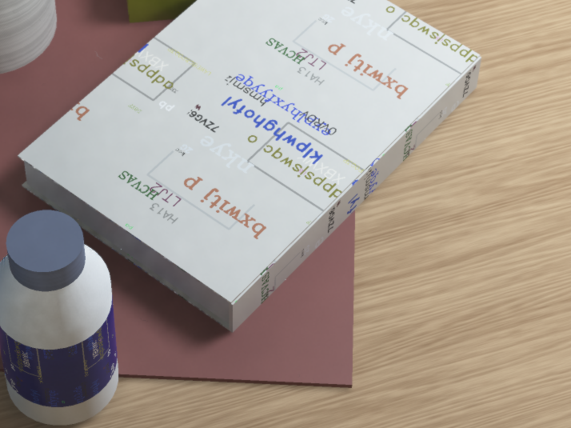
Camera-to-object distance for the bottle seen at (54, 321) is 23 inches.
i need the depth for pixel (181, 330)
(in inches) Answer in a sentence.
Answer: The camera is separated from pixel (181, 330) by 25.8 inches.
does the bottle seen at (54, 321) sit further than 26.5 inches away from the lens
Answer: no
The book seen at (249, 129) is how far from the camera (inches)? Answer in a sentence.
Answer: The distance between the lens and the book seen at (249, 129) is 27.1 inches.
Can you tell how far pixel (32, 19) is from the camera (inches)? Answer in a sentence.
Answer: The distance between the lens and pixel (32, 19) is 28.1 inches.
